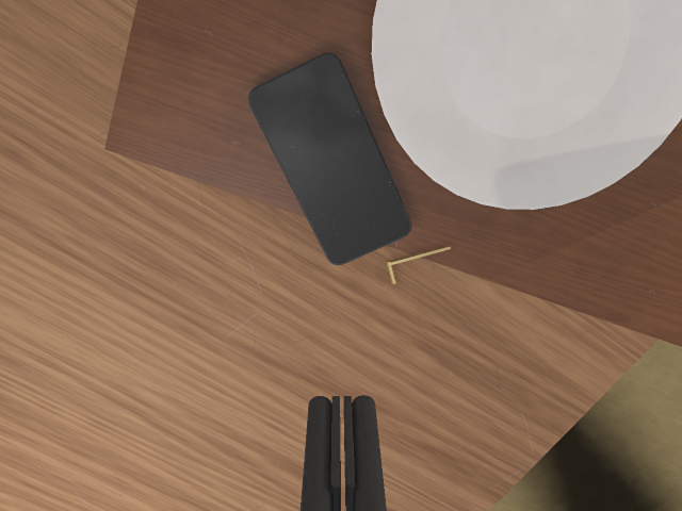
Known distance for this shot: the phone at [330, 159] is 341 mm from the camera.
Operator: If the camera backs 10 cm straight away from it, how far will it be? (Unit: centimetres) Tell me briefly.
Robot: That comes to 44.1 cm.
